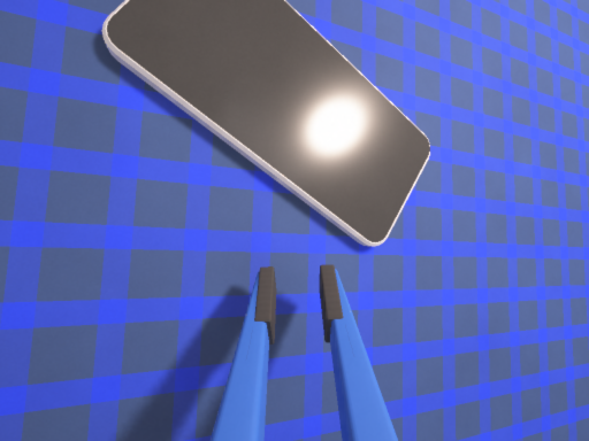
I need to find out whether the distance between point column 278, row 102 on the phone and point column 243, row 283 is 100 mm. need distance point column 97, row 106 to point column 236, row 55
about 63 mm

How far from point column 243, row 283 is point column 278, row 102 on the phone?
about 87 mm

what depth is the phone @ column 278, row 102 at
about 136 mm

